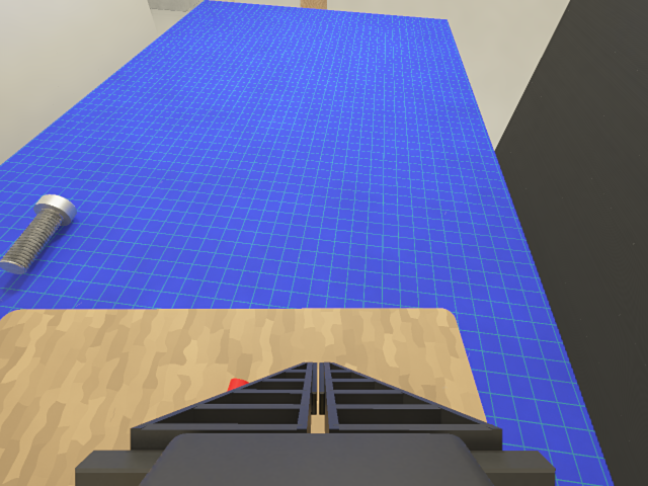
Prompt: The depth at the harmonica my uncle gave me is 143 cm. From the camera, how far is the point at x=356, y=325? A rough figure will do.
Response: ~27 cm

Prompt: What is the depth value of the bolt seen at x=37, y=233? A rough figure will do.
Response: ~30 cm

